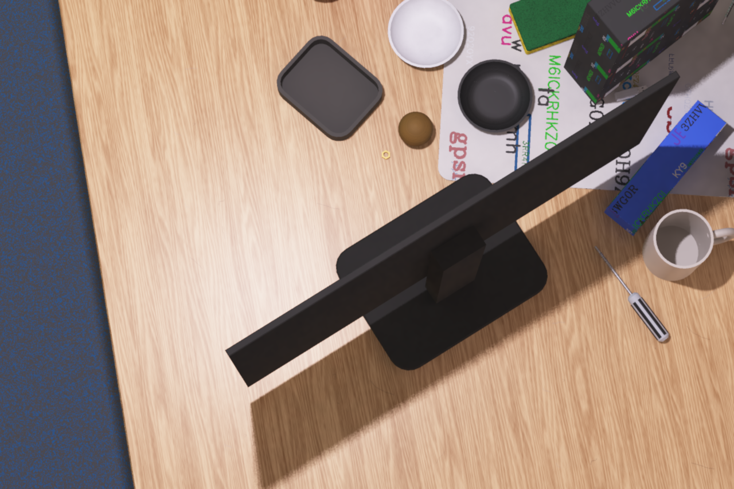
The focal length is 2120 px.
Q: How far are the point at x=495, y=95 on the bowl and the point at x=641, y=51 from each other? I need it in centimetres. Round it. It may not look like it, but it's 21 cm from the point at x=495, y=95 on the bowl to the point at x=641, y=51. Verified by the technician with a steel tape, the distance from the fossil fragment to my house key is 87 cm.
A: 21 cm.
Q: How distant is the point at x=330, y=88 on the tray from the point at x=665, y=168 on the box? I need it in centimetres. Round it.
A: ~42 cm.
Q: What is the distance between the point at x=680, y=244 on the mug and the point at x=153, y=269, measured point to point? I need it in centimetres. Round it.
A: ~63 cm.
